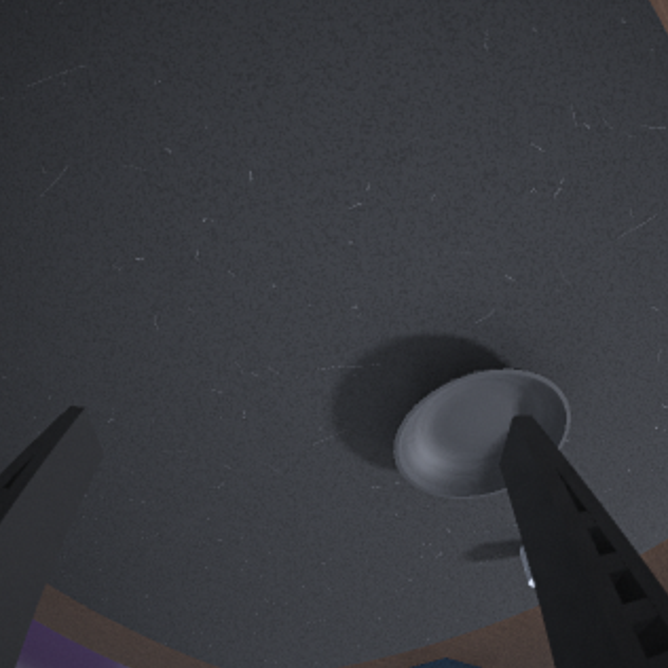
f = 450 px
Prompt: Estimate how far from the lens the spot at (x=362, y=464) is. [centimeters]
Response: Approximately 32.4 cm.

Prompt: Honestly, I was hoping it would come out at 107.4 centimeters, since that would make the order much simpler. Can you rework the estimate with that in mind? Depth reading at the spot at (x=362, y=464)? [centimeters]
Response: It's about 32.4 cm away.

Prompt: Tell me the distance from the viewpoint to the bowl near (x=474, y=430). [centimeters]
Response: It's roughly 29.8 cm from the lens.

